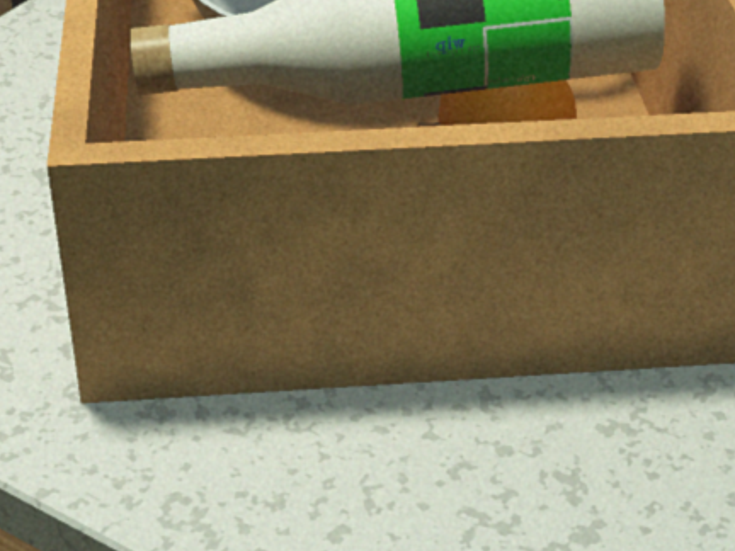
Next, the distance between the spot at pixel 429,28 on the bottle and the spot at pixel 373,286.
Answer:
About 12.1 centimeters, straight-line.
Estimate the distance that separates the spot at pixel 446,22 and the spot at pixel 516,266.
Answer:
Around 11.5 centimeters, point to point.
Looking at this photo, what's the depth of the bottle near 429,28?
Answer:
67.1 centimeters or so.
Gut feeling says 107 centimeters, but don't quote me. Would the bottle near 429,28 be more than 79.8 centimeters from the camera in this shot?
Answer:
no
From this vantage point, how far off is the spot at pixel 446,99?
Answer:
Roughly 73.8 centimeters from the viewpoint.
